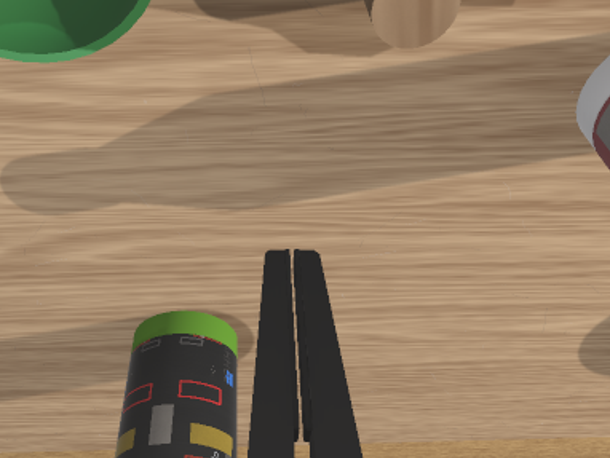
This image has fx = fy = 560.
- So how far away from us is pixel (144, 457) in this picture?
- 259 mm
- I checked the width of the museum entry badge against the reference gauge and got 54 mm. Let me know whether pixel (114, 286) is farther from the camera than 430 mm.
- No
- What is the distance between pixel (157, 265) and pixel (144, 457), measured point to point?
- 90 mm
